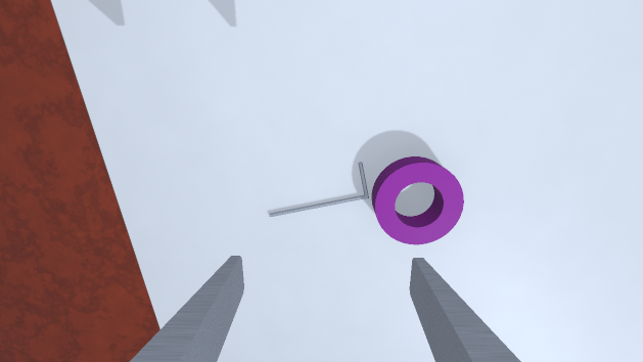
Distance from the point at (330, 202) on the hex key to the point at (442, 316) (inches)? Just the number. 5.6
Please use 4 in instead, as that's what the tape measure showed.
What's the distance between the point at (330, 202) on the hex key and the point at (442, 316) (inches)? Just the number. 4
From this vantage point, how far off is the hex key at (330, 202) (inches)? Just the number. 6.2
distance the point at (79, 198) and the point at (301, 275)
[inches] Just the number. 27.9
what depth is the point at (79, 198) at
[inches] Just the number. 26
